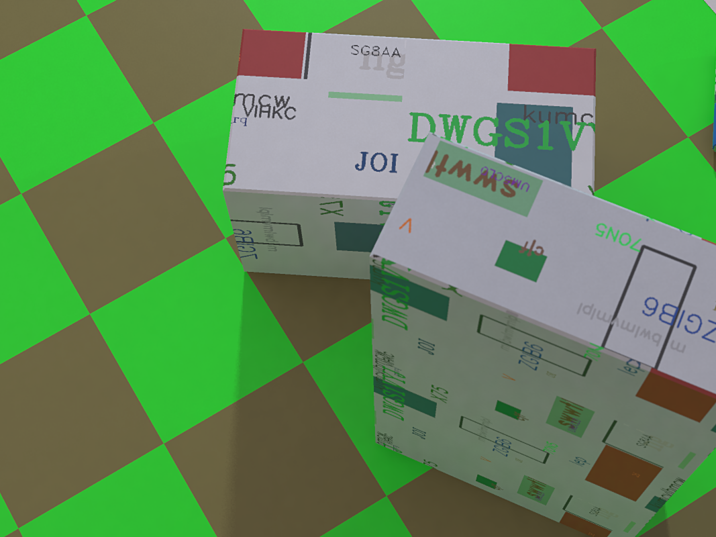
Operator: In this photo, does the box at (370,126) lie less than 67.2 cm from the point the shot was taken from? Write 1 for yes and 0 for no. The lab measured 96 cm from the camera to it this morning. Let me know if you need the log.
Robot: 0
